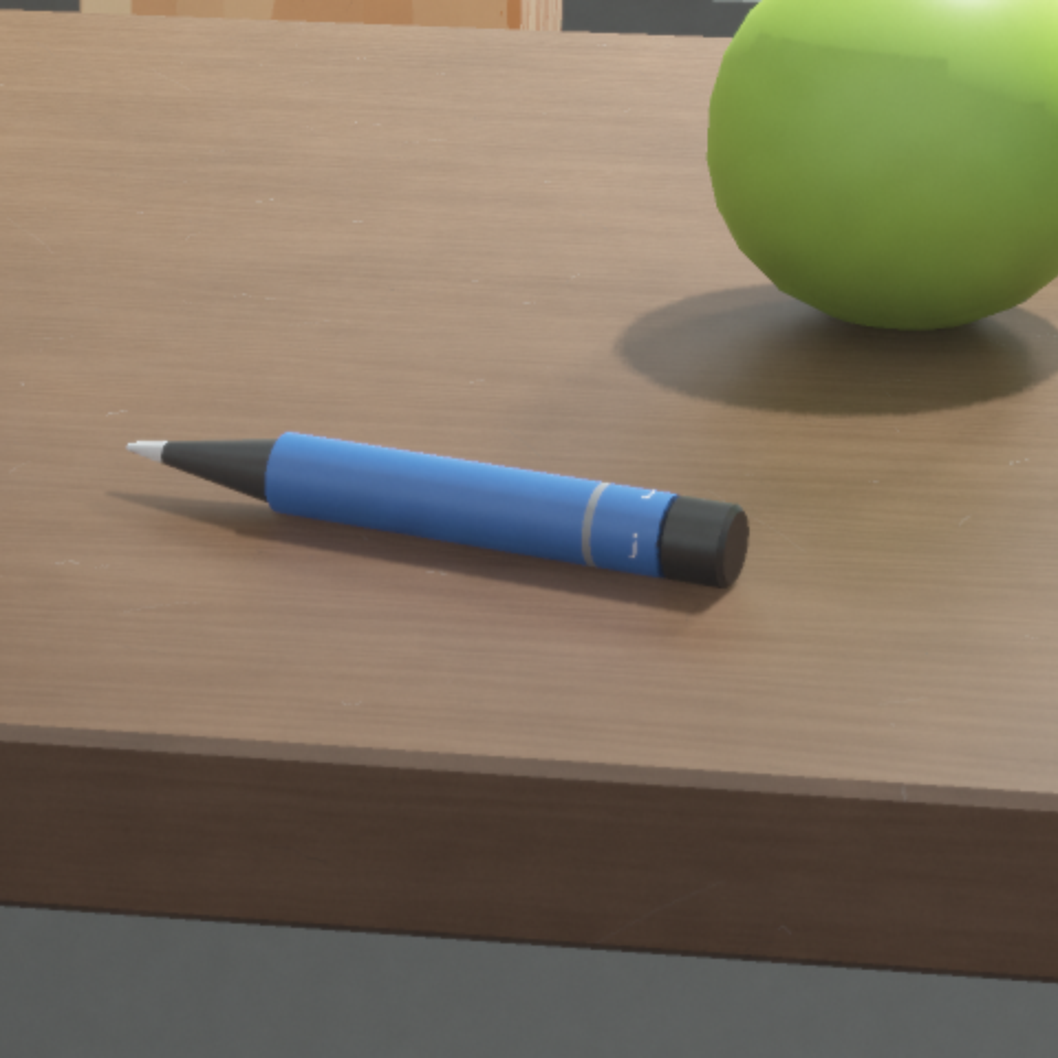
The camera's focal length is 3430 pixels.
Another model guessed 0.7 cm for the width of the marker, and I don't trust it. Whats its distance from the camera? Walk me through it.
Physical span ≈ 1.4 cm
Edges: (431, 537), (444, 456)
Apparent span = √((444 - 431)² + (537 - 456)²) = 82 px
Depth = focal length · physical span / apparent span = 3430 · 1.4 / 82 = 58.6 cm
